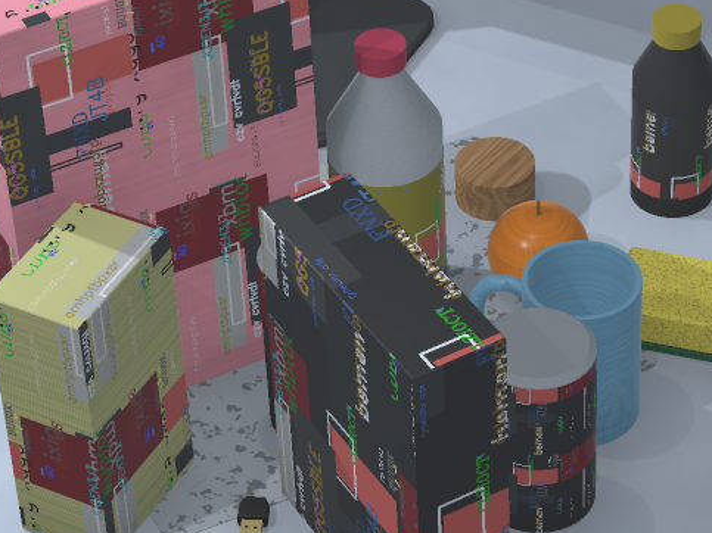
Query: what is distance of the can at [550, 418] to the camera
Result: Its depth is about 1.77 m.
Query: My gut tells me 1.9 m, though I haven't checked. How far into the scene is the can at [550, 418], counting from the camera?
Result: Depth: 1.77 m.
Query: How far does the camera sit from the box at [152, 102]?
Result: It's 1.79 m away.
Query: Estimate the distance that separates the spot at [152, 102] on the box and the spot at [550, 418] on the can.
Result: Roughly 0.28 m in a straight line.
